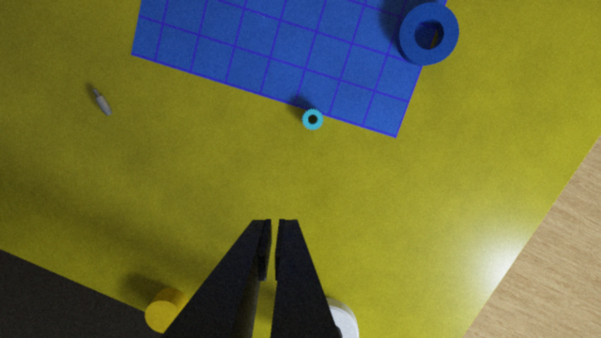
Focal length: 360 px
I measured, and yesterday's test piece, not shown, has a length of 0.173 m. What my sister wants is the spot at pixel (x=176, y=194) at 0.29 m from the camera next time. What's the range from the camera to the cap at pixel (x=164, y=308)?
Around 0.458 m.
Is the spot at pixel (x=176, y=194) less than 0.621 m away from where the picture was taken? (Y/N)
Y
